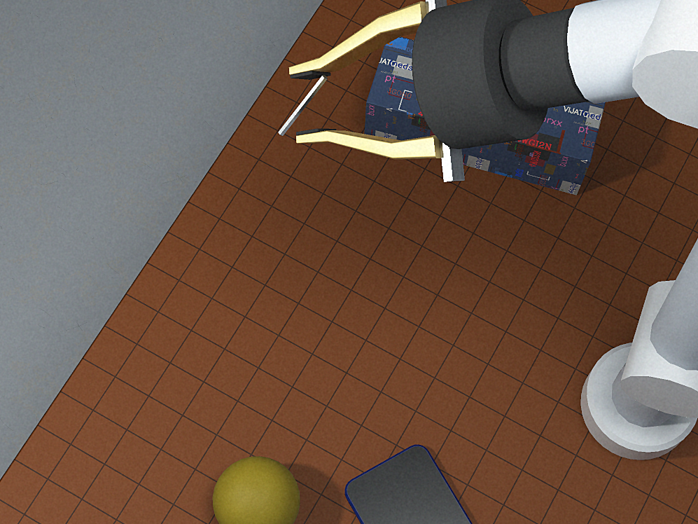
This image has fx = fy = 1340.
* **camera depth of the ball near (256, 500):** 985 mm
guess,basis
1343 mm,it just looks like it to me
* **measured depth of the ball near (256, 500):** 985 mm
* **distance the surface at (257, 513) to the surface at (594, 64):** 463 mm
